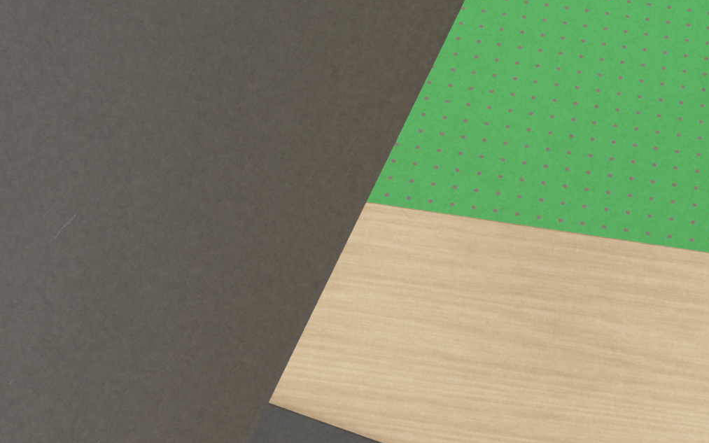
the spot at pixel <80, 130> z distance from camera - 456 millimetres
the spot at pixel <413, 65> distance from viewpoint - 782 millimetres
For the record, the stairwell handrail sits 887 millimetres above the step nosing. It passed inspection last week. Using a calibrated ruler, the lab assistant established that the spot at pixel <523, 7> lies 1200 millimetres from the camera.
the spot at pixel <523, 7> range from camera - 1200 millimetres
